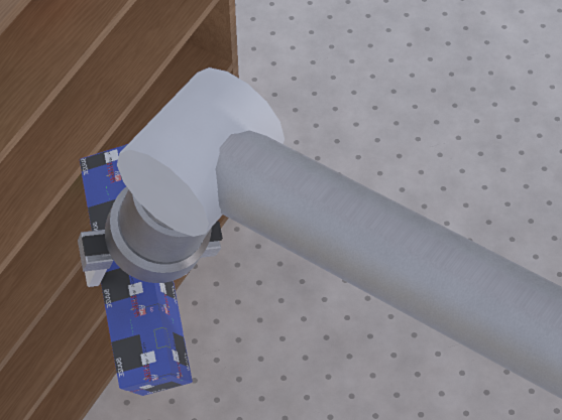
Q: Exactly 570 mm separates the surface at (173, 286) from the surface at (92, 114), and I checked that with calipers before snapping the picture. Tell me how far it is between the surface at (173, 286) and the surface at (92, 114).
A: 570 mm
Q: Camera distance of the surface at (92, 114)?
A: Around 1727 mm
